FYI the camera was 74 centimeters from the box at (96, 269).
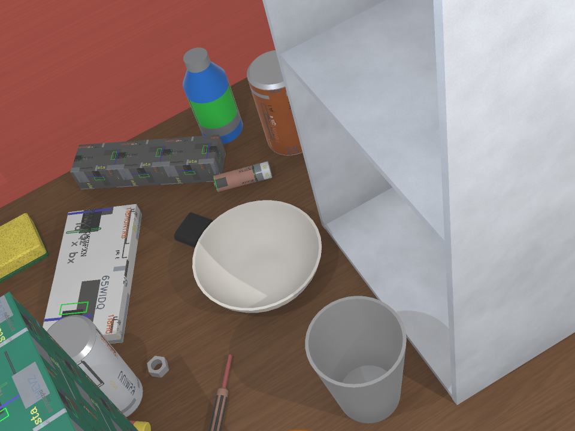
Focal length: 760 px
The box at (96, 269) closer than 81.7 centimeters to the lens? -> Yes.
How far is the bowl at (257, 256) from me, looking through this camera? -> Approximately 73.1 centimeters.
